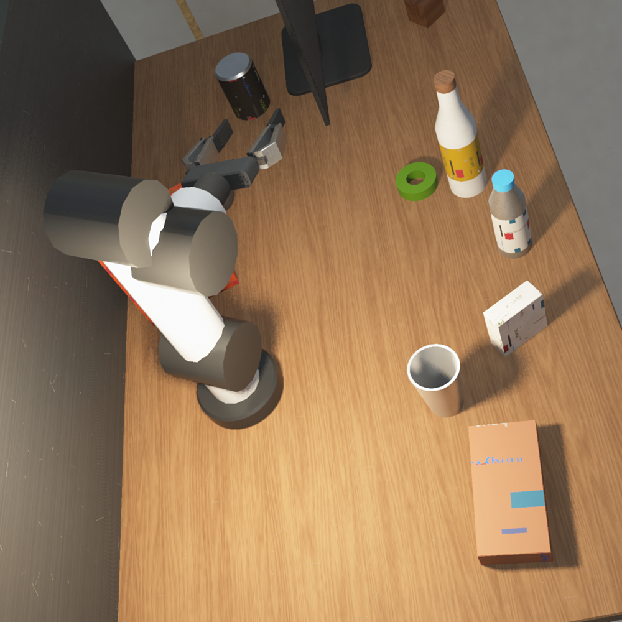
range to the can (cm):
157
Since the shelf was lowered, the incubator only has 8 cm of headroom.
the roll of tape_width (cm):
7
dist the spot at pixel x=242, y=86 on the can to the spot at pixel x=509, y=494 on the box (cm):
90
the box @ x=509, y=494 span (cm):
18
